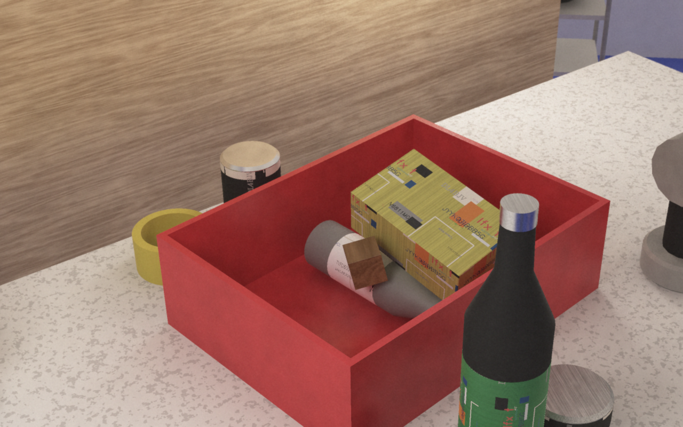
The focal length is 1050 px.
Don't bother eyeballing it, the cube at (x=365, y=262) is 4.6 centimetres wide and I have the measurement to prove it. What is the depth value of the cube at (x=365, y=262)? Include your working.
Physical size = 4.6 cm (as stated)
Endpoints: (349, 267), (381, 257)
Size in pixels = sqrt((381 - 349)^2 + (267 - 257)^2) = 34 px
Depth = focal length * physical size / size in pixels = 1050 * 4.6 / 34 = 142.1 cm
